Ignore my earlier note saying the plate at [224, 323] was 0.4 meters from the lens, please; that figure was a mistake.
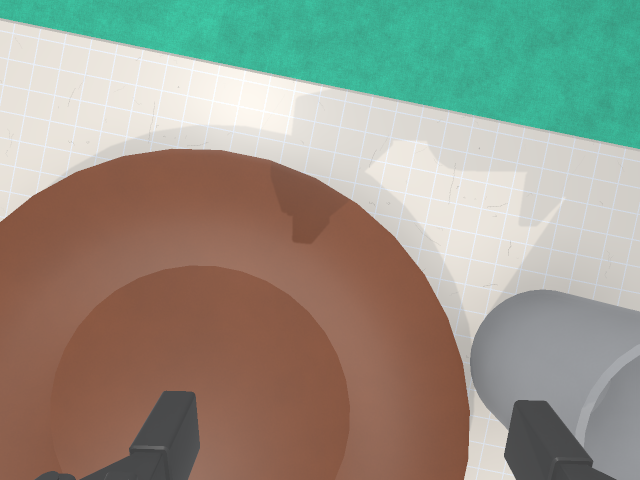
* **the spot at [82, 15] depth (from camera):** 1.035 meters
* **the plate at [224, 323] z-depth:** 0.2 meters
